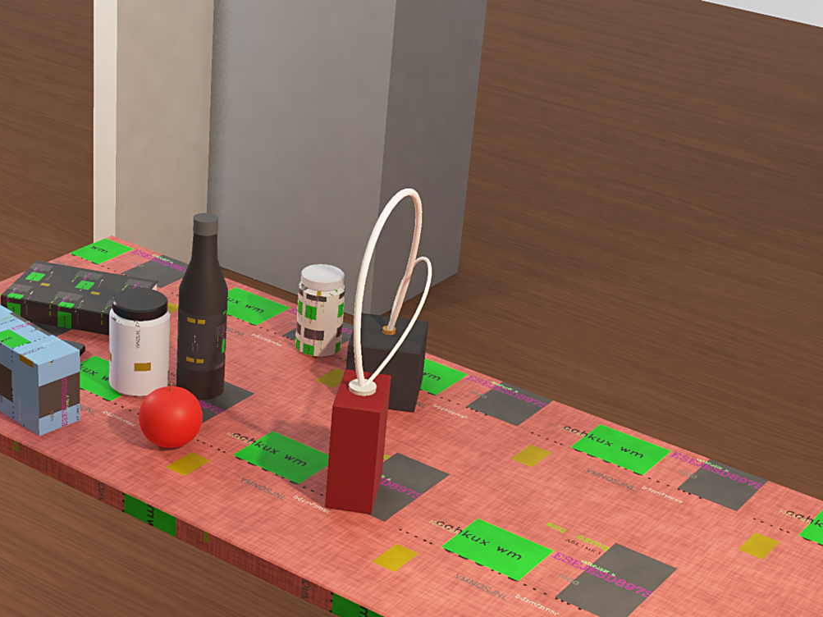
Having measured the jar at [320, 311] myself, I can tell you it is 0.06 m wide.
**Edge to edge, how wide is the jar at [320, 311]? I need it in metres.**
The stated value is 0.06 m.

